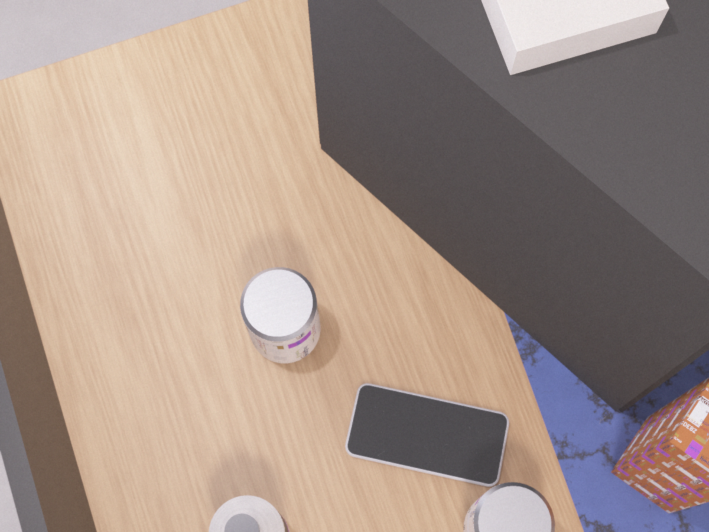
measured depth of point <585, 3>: 78.9 centimeters
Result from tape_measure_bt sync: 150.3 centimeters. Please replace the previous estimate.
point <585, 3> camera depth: 150.3 centimeters
